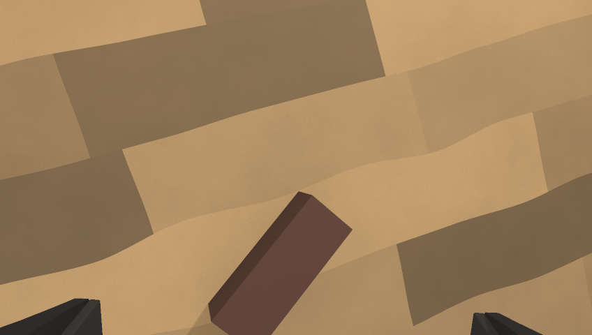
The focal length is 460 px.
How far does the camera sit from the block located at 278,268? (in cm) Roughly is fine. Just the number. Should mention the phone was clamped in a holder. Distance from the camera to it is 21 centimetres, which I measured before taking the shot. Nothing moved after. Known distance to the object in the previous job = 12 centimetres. 21
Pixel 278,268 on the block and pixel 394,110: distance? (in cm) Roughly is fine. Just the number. 11
